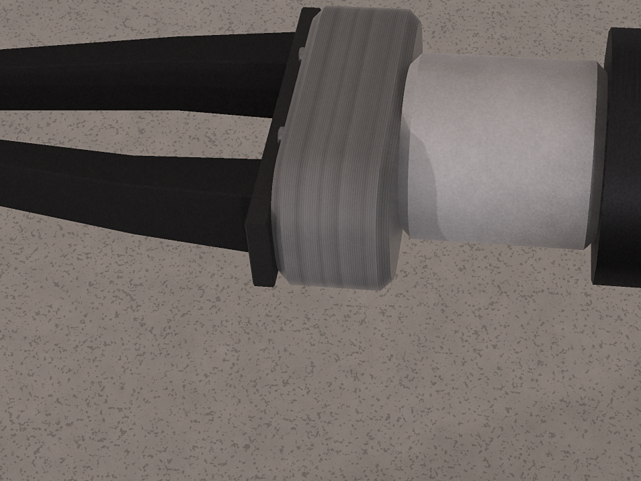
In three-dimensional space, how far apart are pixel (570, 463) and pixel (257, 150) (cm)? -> 60.8 centimetres.
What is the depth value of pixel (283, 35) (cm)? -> 41.7 centimetres.
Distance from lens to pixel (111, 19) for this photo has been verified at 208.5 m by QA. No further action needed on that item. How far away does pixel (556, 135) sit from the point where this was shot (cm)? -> 36.5 centimetres.
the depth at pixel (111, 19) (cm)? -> It looks closer to 208.5 centimetres, so I'd double-check that 208.5 m.
